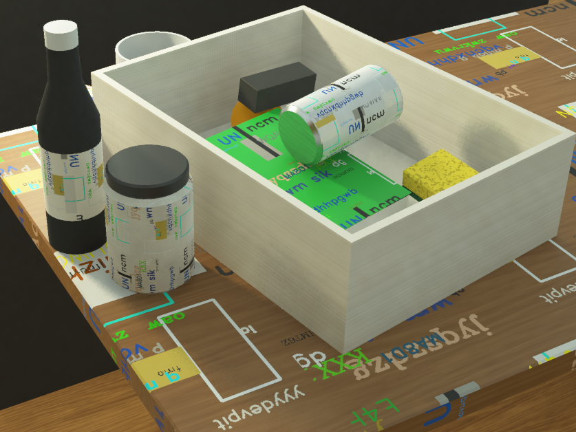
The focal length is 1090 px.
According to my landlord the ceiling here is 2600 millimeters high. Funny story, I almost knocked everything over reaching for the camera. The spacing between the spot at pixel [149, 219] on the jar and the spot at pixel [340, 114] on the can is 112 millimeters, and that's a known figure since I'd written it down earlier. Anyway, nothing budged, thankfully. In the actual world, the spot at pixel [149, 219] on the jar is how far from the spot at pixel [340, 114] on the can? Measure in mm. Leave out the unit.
112
